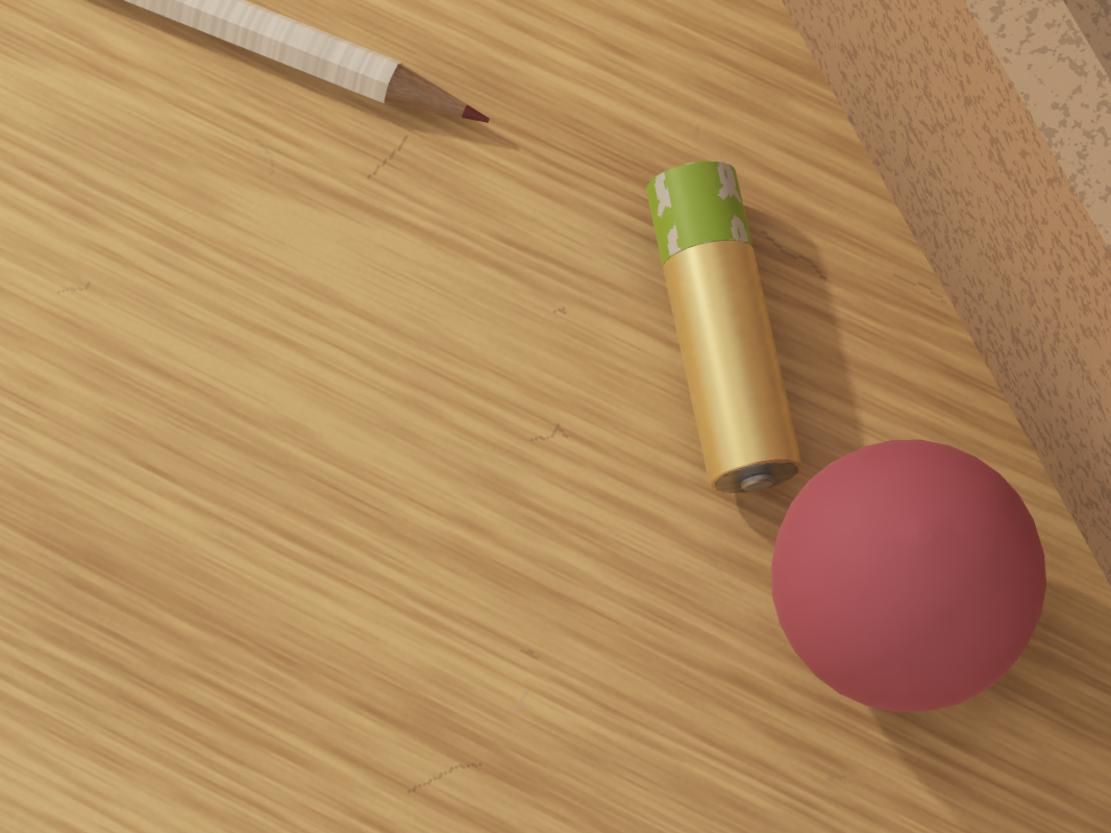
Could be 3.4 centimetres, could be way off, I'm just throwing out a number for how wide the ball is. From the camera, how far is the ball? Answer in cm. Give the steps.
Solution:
Physical size: about 3.9 cm
Endpoints: (771, 576), (1045, 576)
Size in the image = 1045 - 771 = 274 px
Focal length: about 3320 px
Distance = focal length * physical size / size in the image = 3320 * 3.9 / 274 = 47.3 cm
